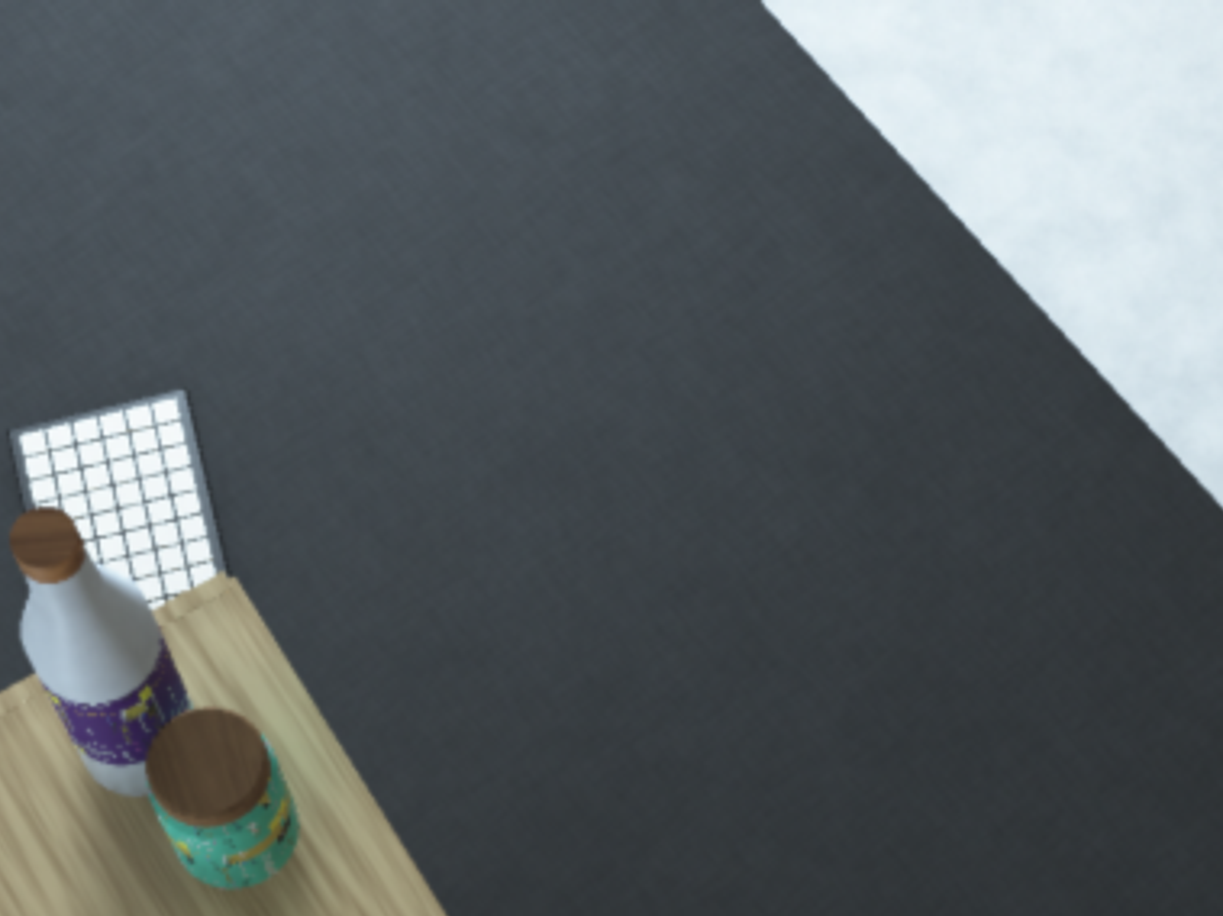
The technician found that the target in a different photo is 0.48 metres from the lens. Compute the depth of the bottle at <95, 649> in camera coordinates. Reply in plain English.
The camera is 1.68 metres from the bottle at <95, 649>.

